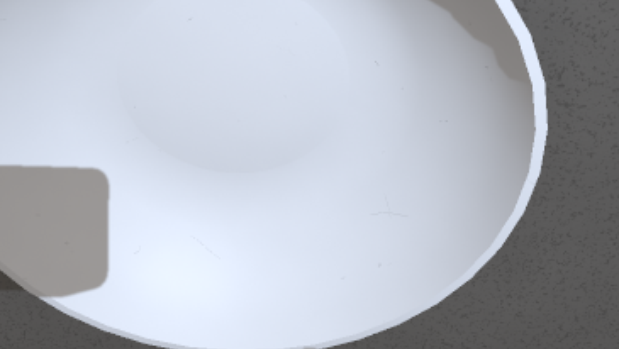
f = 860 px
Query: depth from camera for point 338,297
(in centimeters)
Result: 29.3 centimeters
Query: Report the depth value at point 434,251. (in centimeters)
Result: 27.7 centimeters
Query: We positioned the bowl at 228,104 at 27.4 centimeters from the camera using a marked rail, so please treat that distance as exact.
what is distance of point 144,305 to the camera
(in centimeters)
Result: 29.3 centimeters
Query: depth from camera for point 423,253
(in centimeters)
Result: 28 centimeters
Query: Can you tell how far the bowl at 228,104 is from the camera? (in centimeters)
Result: 27.4 centimeters
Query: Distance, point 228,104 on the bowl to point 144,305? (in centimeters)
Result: 7.7 centimeters
